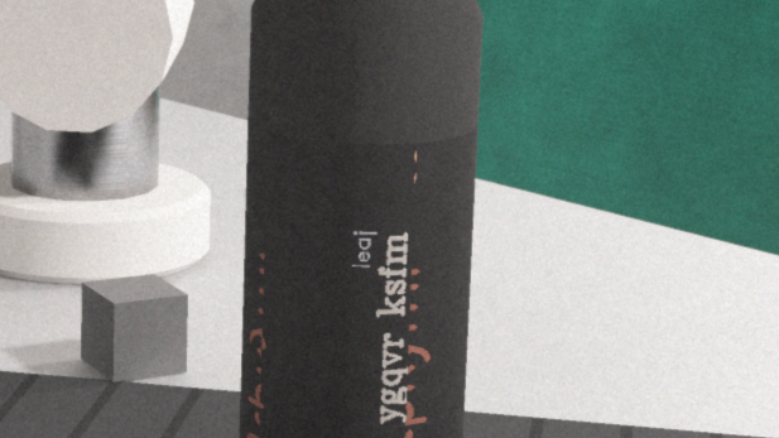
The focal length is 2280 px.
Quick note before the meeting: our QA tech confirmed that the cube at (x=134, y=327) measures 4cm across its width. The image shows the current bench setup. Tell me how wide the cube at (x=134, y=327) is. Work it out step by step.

Actual span ≈ 4.0 cm (given)
There's nothing to calculate: the width is 4.0 cm.
